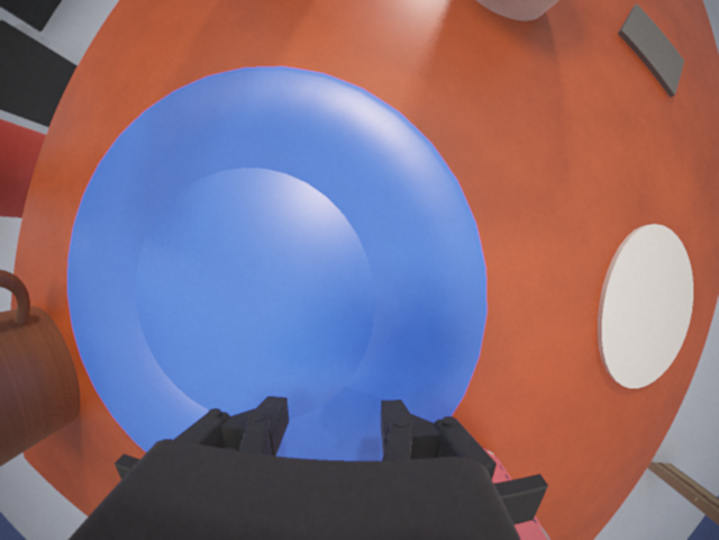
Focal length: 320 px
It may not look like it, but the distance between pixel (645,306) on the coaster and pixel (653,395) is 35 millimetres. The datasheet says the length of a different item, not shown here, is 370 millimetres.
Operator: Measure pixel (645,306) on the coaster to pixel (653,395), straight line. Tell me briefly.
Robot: Straight line: 35 millimetres.
